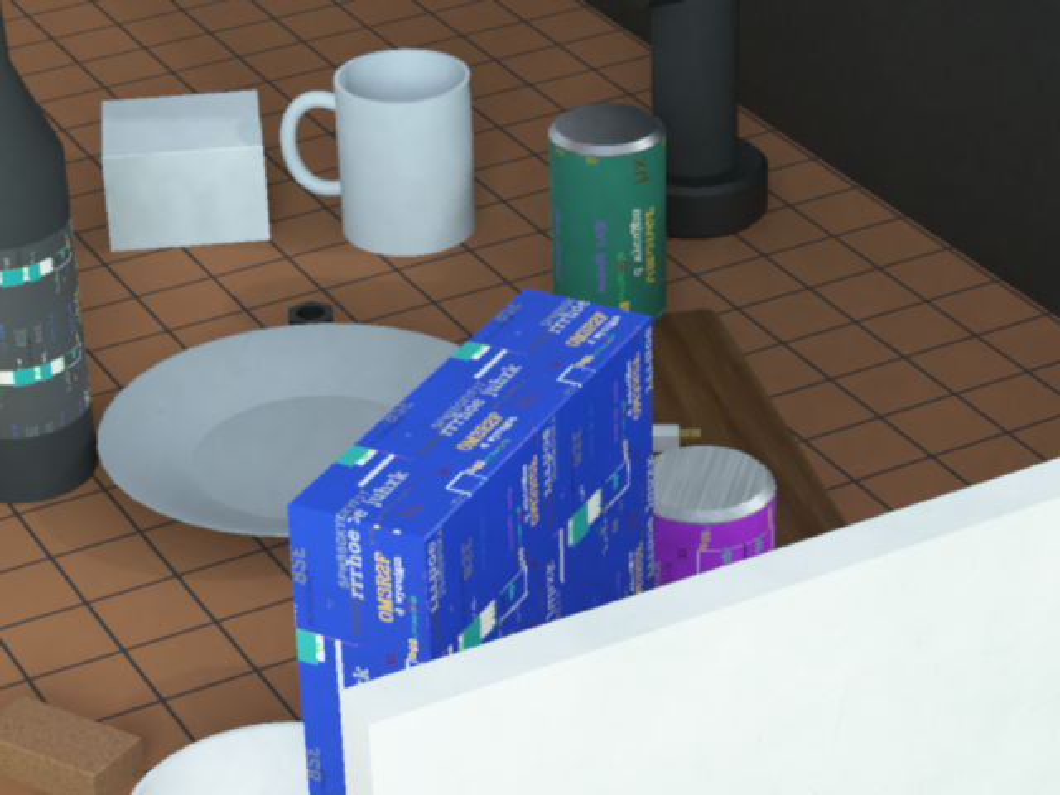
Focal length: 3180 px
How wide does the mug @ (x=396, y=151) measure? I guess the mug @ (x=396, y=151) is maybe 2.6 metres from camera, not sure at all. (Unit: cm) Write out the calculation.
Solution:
Distance from the camera ≈ 193.4 cm
Endpoints: (284, 157), (473, 150)
Apparent size = sqrt((473 - 284)^2 + (157 - 150)^2) = 189 px
Actual size = distance from the camera * apparent size / focal length = 193.4 * 189 / 3180 = 11.5 cm
